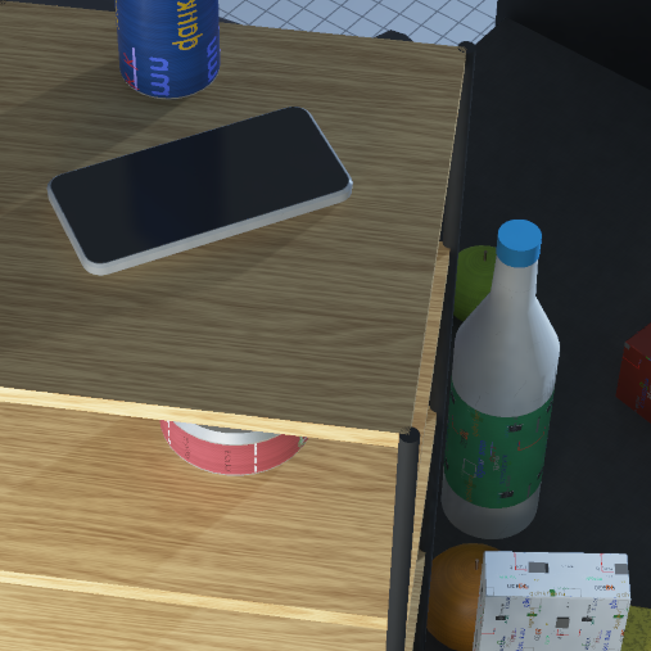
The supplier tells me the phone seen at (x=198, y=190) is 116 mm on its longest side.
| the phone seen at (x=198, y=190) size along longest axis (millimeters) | 116 |
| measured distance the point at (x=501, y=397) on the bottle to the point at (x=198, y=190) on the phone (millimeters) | 442 |
